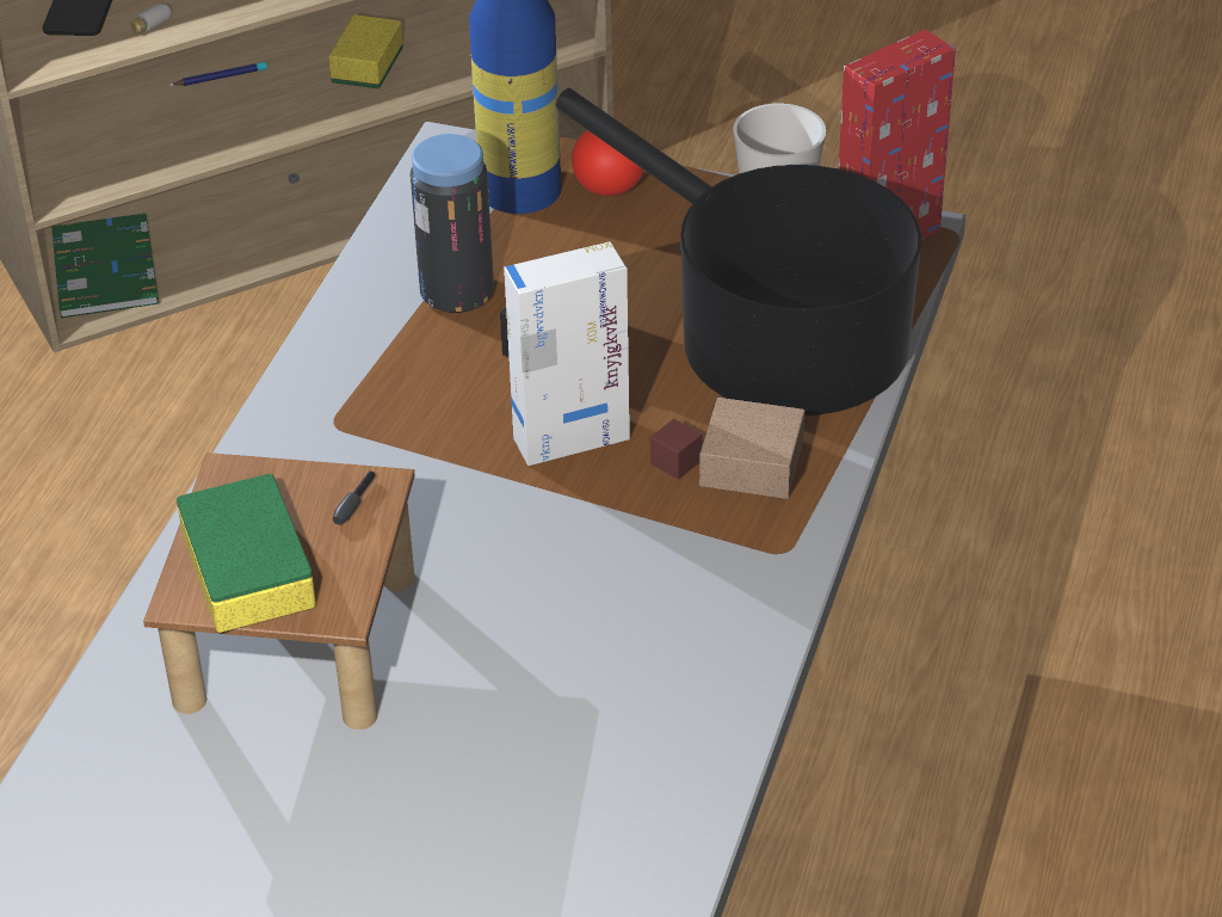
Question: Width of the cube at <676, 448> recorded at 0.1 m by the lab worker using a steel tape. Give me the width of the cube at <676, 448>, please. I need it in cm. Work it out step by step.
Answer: Physical span ~ 10.0 cm (your figure)
There's nothing to calculate: the width is 10.0 cm.
